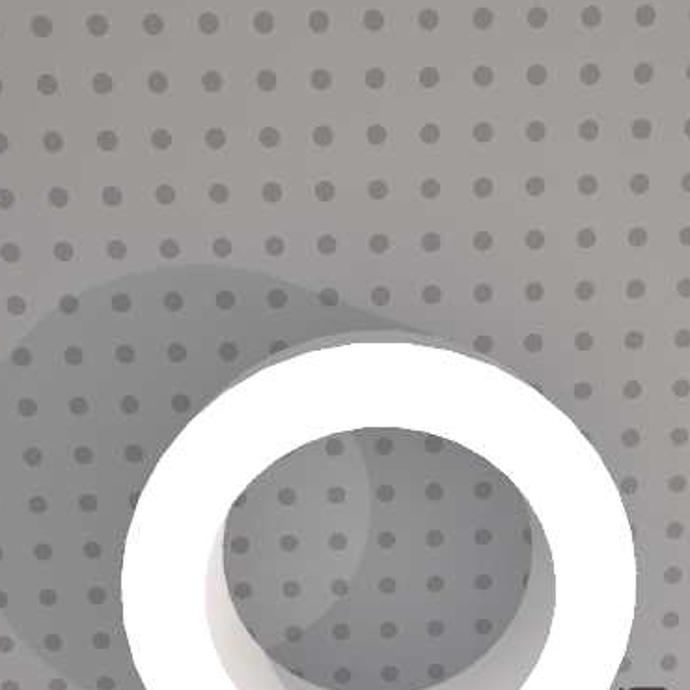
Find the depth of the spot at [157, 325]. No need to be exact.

Roughly 19 cm.

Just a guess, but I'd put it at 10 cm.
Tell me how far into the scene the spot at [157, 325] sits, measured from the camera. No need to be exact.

Roughly 19 cm.

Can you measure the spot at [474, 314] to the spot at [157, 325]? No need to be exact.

Roughly 7 cm.

